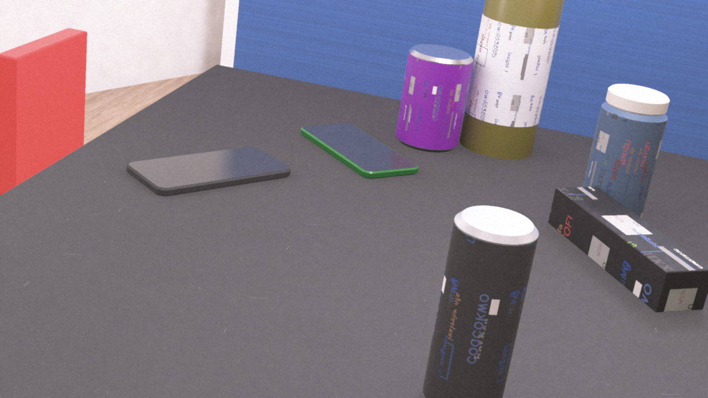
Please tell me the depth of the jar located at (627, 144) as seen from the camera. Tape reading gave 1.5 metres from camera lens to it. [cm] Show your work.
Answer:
Depth = 150.0 cm (as stated)
So the depth is 150.0 cm.
